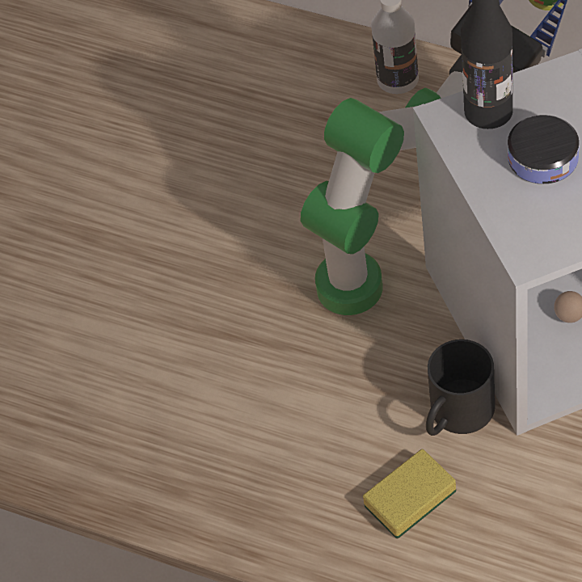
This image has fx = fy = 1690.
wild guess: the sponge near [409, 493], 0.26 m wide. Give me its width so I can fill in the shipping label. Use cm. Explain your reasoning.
Distance ≈ 211.7 cm
Endpoints: (392, 471), (427, 514)
Span in the image = √((427 - 392)² + (514 - 471)²) = 55 px
Physical span = distance · span in the image / focal length = 211.7 · 55 / 1690 = 6.9 cm
